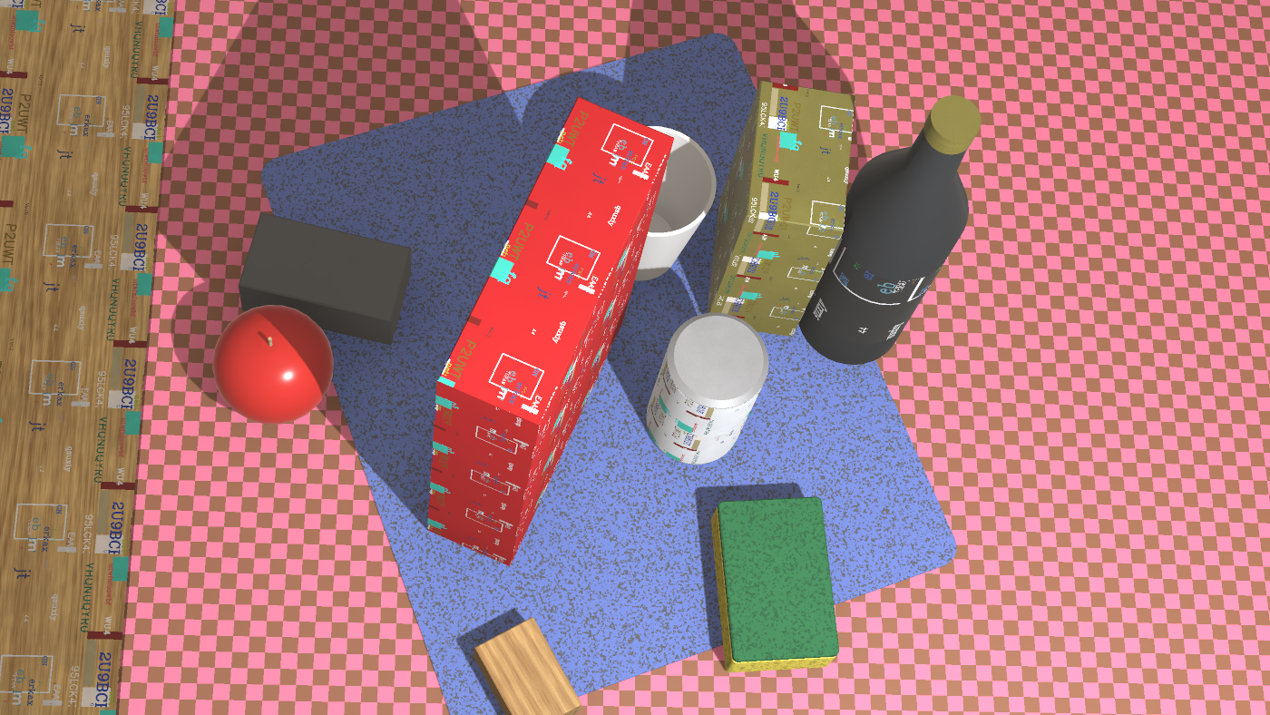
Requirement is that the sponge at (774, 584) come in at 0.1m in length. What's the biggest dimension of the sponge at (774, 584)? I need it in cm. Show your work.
Distance from the camera ≈ 138.0 cm
Endpoints: (766, 499), (783, 669)
Size in pixels = √((783 − 766)² + (669 − 499)²) = 171 px
Focal length ≈ 2090 px
Real size = distance from the camera × size in pixels / focal length = 138.0 × 171 / 2090 = 11.3 cm
